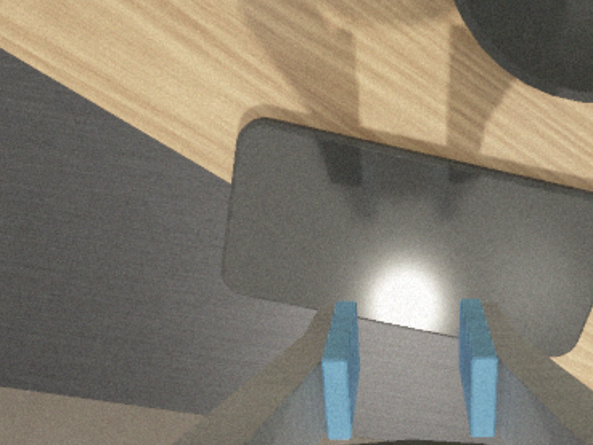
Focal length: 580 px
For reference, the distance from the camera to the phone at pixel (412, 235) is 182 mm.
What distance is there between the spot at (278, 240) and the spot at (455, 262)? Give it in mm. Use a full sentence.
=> A string stretched from the spot at (278, 240) to the spot at (455, 262) would measure 57 millimetres.
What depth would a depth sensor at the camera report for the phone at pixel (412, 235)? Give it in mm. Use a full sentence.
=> The distance between the lens and the phone at pixel (412, 235) is 182 millimetres.
